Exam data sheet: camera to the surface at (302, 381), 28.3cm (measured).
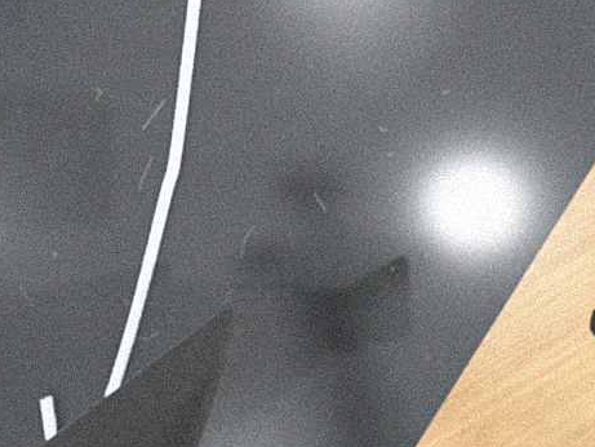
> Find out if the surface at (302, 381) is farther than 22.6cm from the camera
Yes
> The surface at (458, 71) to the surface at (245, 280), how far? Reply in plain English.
Straight line: 18.1cm.
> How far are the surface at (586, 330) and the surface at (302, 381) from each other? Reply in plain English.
It comes to 18.4cm.
